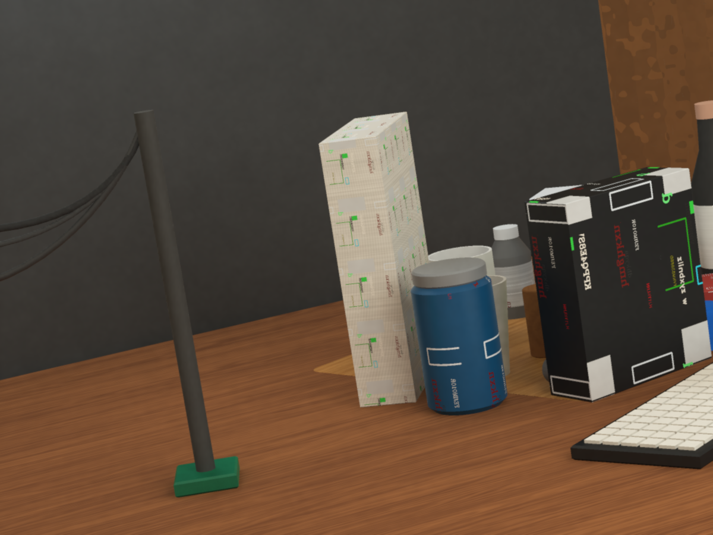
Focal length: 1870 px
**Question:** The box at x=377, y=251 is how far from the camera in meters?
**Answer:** 1.93 m

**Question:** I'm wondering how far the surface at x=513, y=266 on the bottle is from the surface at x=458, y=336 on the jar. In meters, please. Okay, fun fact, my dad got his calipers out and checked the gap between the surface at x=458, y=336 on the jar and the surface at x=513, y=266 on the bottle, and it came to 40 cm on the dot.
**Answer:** 0.4 m

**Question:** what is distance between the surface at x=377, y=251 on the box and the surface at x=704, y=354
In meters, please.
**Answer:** 0.35 m

